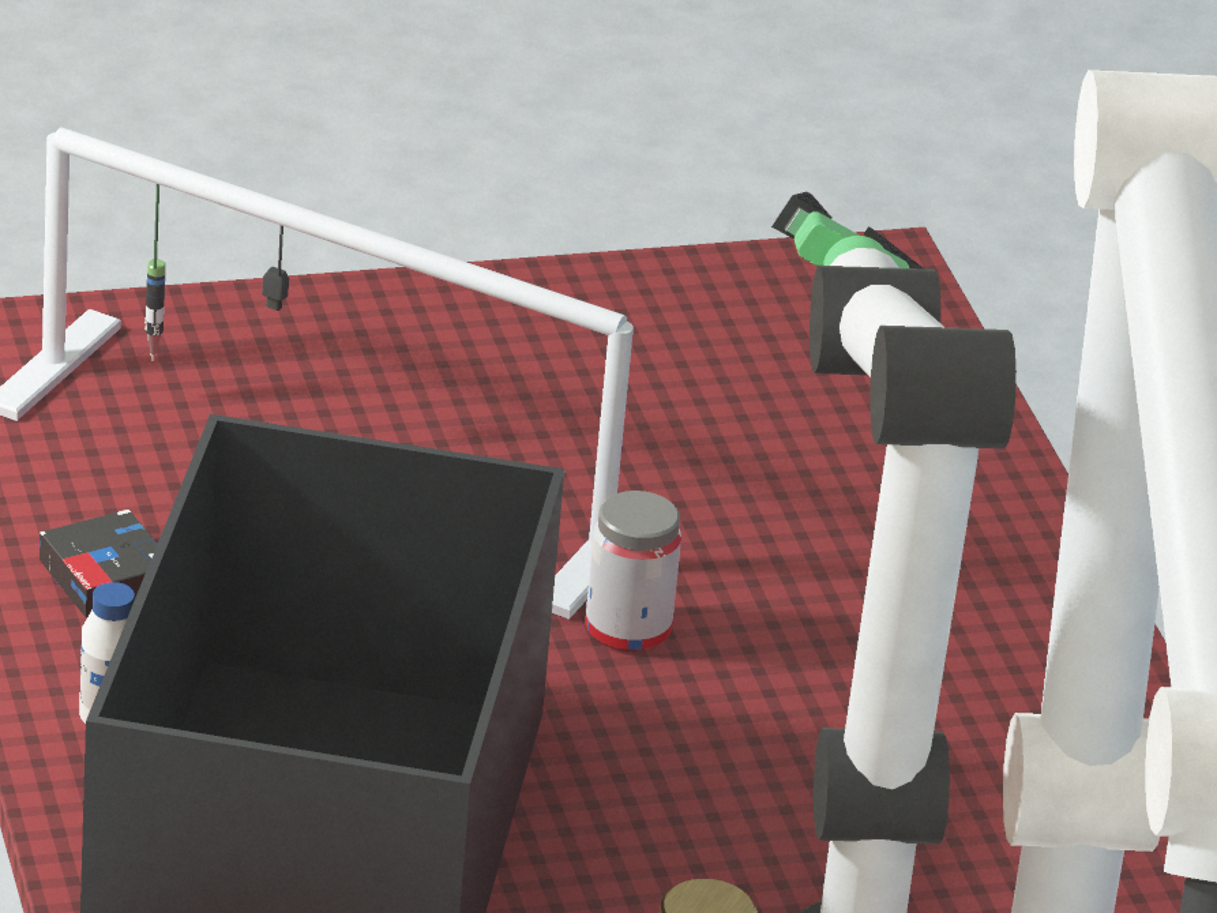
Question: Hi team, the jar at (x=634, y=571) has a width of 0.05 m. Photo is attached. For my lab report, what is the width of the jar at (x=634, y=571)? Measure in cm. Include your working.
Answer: True span = 5.0 cm (from the question)
No estimate is needed, so the answer is 5.0 cm.
